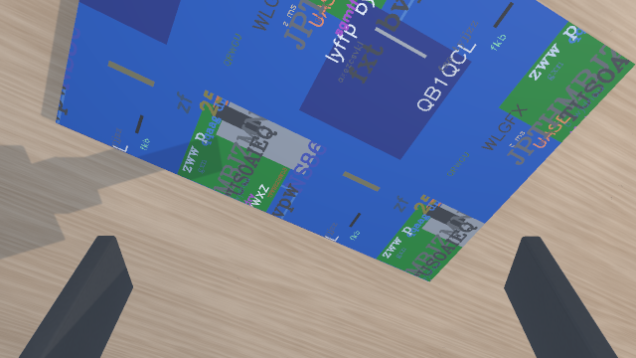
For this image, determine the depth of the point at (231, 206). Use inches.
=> 10.2 inches
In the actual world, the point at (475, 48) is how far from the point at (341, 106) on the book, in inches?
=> 2.5 inches
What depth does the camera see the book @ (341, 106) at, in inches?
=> 7.9 inches
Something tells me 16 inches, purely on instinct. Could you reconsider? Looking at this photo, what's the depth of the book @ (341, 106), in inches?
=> 7.9 inches
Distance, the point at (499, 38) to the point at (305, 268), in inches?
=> 7.1 inches
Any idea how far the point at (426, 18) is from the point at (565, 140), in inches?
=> 4.4 inches
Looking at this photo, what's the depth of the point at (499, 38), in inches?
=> 7.1 inches
